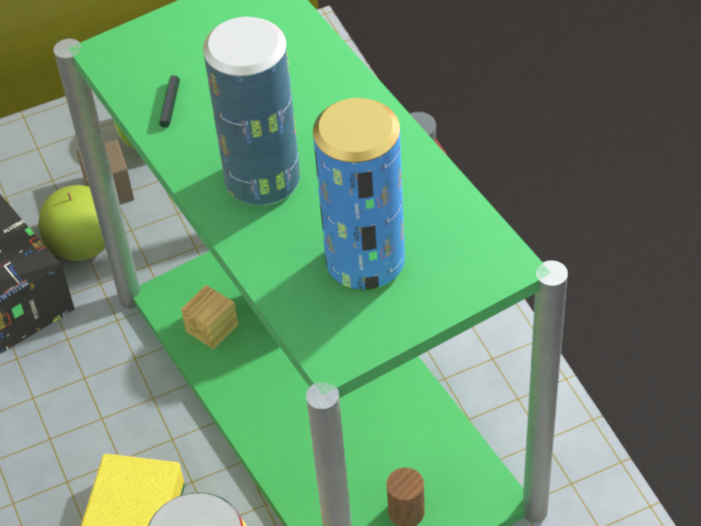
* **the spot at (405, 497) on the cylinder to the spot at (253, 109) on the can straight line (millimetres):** 373
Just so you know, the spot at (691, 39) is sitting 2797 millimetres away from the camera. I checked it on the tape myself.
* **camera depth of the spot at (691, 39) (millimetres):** 2797
